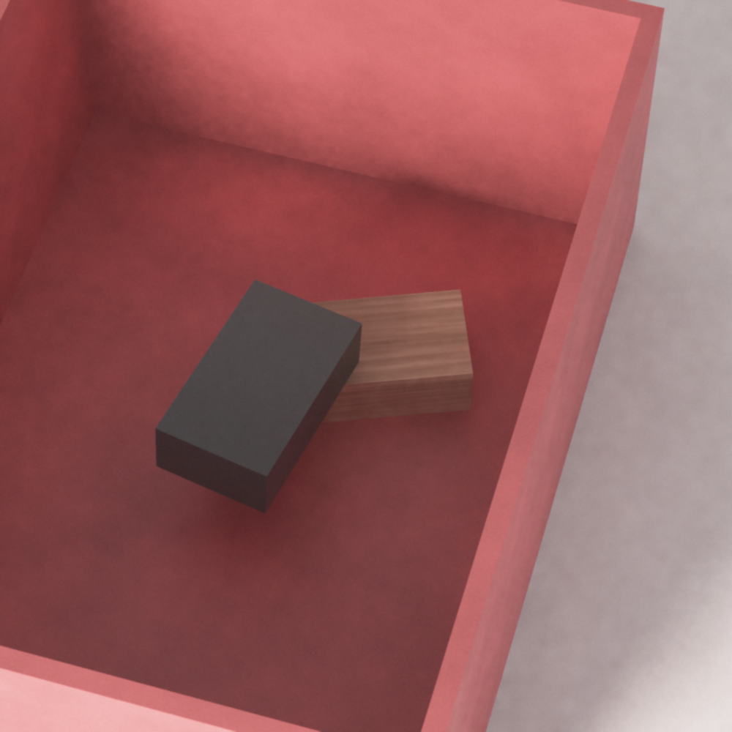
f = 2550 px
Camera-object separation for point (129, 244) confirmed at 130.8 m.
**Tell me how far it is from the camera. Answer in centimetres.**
It looks closer to 130.8 centimetres, so I'd double-check that 130.8 m.

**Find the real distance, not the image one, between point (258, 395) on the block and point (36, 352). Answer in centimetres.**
Approximately 15.1 centimetres.

